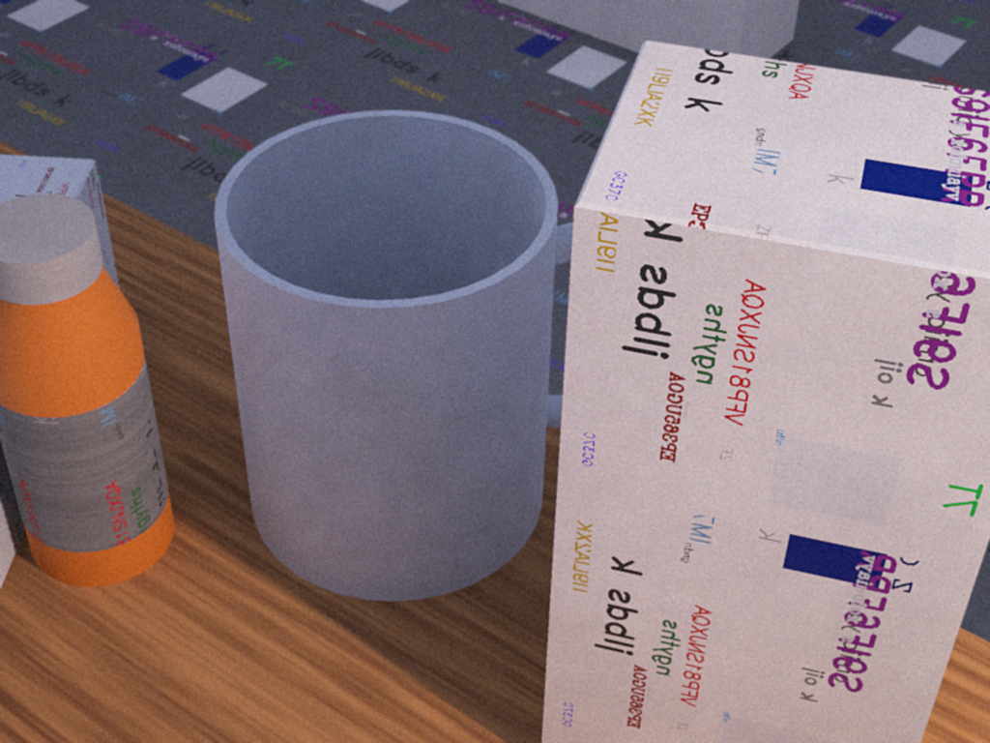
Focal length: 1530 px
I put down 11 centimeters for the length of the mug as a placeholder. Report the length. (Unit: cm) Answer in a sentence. It's 14 centimeters long.
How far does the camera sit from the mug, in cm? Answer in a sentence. The camera is 38.9 centimeters from the mug.
